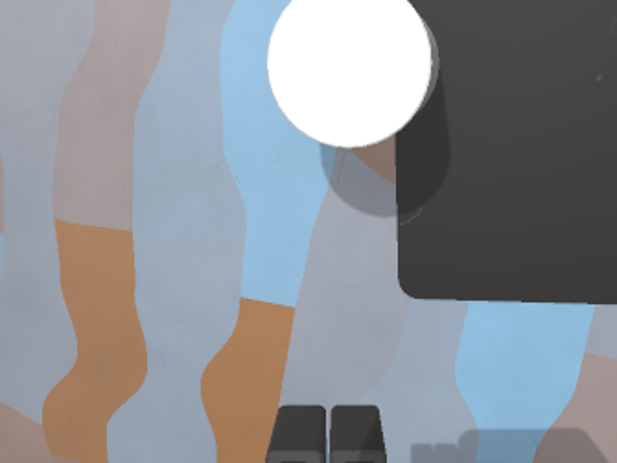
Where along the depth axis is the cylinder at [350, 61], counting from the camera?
8.1 inches
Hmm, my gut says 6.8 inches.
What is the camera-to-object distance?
8.1 inches
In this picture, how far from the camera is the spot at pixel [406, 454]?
12.7 inches
